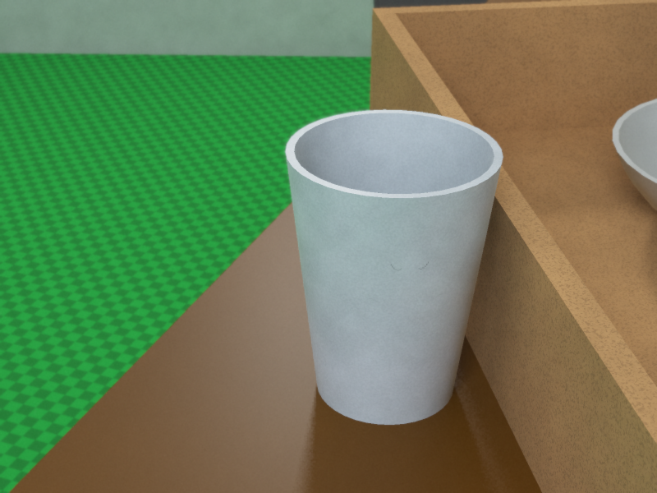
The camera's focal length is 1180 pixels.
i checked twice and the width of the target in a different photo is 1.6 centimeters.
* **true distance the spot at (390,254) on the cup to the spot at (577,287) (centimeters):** 6.1
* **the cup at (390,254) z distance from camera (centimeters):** 39
